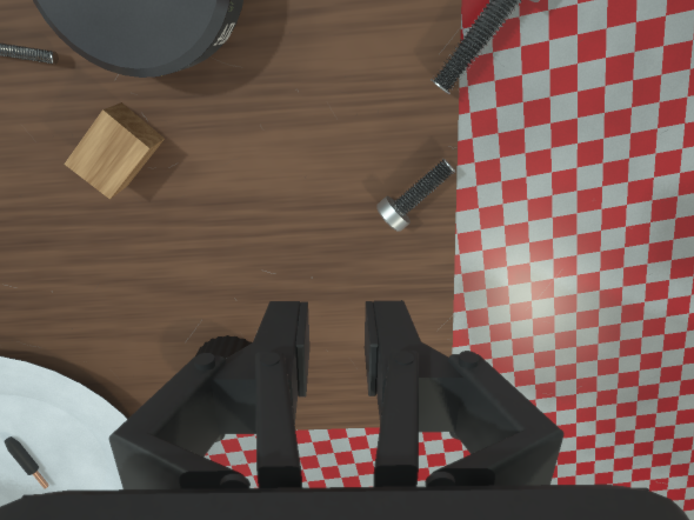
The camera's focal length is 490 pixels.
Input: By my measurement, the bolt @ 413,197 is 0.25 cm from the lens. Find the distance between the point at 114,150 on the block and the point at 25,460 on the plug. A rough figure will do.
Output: approx 0.26 m
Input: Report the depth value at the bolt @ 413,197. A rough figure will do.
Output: 0.25 cm can't be right. It looks like about 0.25 m.
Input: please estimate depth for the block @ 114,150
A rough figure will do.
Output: I'd say 0.24 m.
